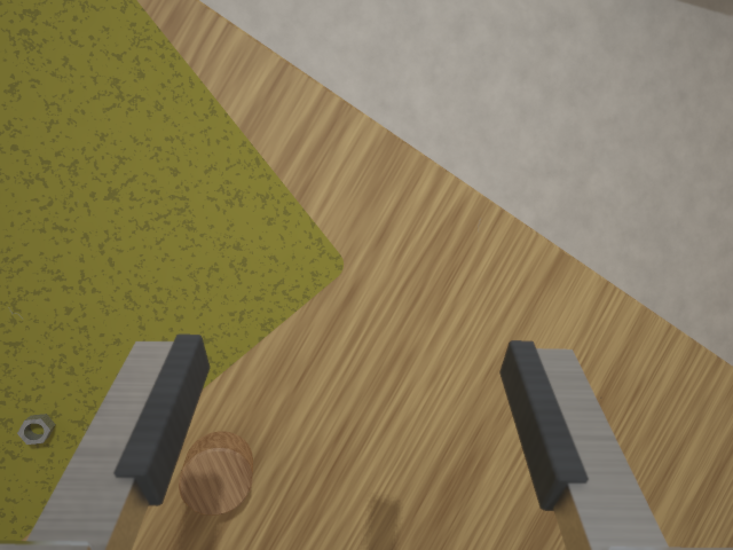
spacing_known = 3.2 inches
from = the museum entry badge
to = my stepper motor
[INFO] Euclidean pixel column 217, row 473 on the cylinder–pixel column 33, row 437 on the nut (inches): 3.8
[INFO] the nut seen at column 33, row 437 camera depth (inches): 9.2
